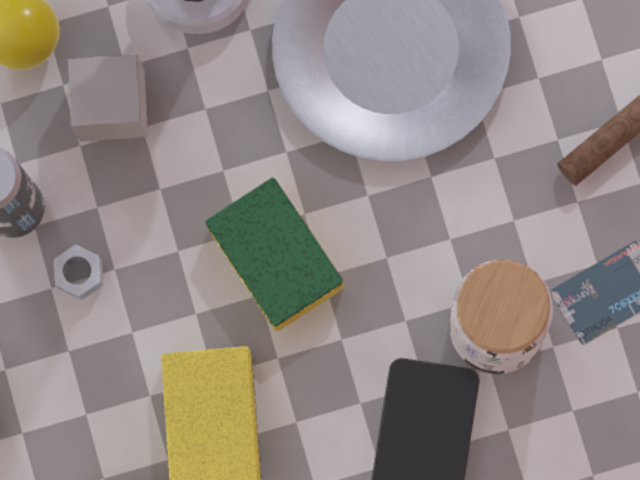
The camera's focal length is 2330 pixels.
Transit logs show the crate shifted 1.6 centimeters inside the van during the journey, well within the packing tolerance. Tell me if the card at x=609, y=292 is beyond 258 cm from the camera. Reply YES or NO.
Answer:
NO
